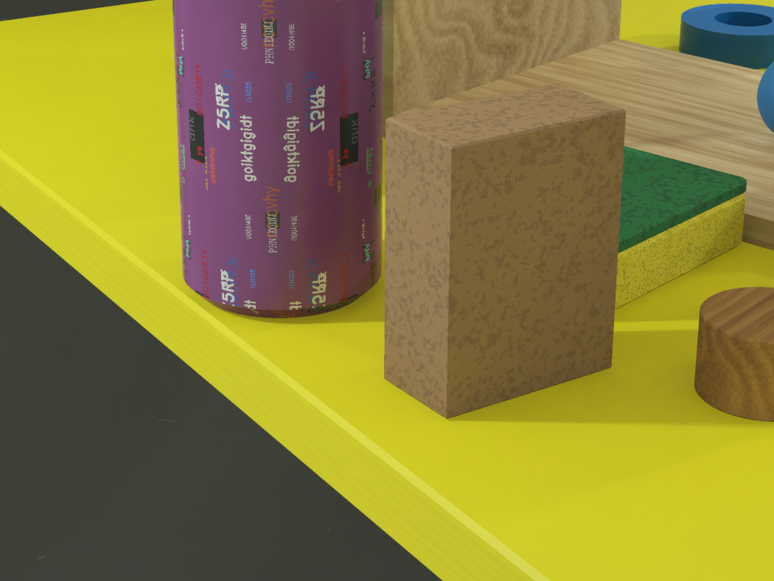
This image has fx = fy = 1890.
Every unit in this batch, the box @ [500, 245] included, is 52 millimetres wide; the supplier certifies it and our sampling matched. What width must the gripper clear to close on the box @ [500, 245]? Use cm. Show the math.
Real size ≈ 5.2 cm, as given
There's nothing to calculate: the width is 5.2 cm.
